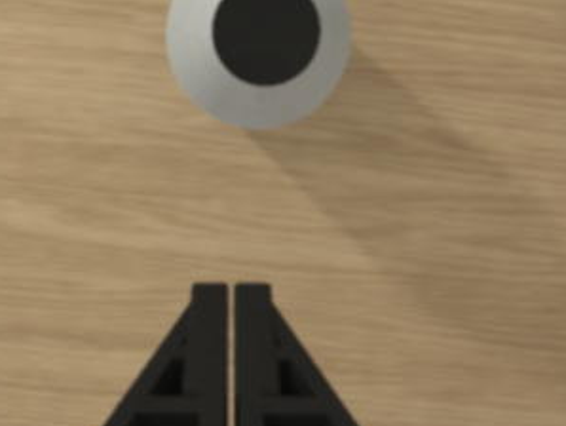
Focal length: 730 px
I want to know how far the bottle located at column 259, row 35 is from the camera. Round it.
about 8 inches
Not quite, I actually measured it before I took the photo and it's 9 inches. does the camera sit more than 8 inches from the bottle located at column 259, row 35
yep
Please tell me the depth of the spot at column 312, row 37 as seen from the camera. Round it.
about 9 inches
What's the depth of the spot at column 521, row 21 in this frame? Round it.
about 16 inches
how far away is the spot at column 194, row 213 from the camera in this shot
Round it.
about 16 inches
